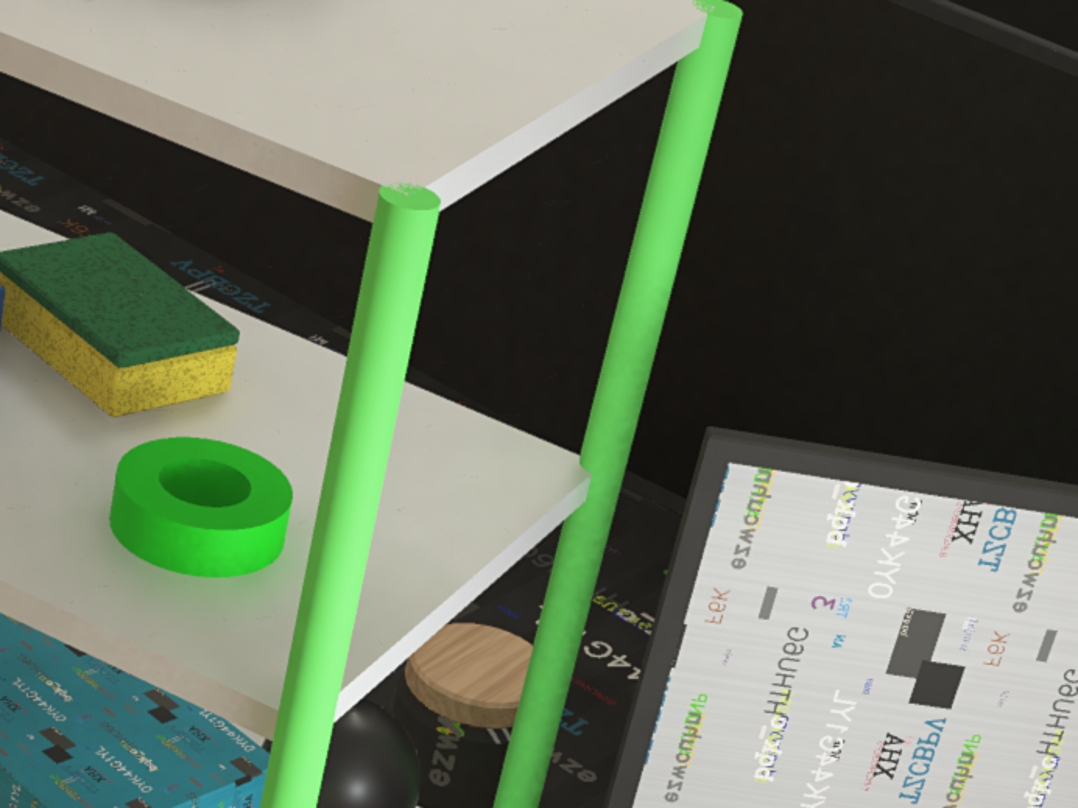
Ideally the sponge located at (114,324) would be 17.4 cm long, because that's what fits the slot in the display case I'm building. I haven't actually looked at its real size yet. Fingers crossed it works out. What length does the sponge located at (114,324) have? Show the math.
Depth ≈ 108.3 cm
Edge pixels: (15, 249), (205, 396)
Apparent size = √((205 − 15)² + (396 − 249)²) = 240 px
Focal length ≈ 2910 px
Actual size = depth × apparent size / focal length = 108.3 × 240 / 2910 = 8.9 cm
